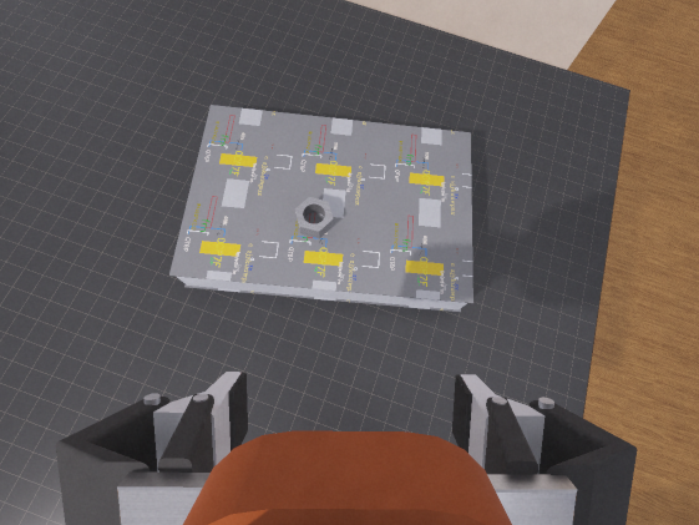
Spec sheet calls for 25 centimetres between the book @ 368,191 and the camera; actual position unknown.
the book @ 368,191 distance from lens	32 centimetres.
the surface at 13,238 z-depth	32 centimetres.
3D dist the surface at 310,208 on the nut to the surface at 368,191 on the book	5 centimetres.
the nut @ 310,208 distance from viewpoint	30 centimetres.
